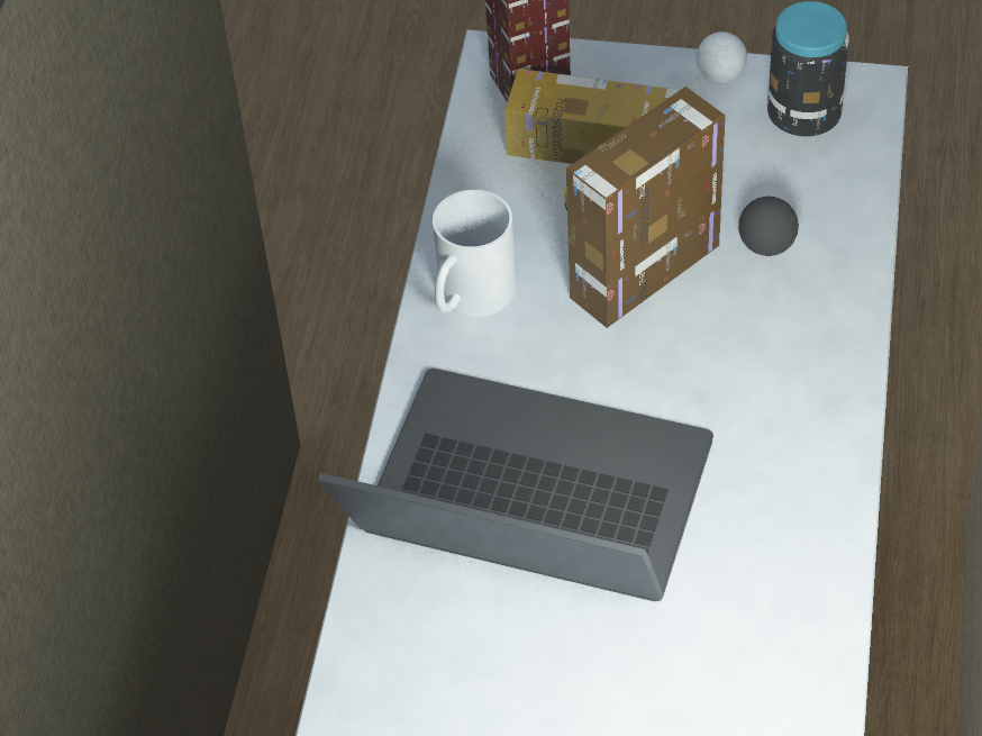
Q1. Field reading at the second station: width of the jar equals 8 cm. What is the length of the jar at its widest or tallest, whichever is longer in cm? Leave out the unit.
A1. 15

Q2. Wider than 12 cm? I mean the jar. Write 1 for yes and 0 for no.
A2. 0

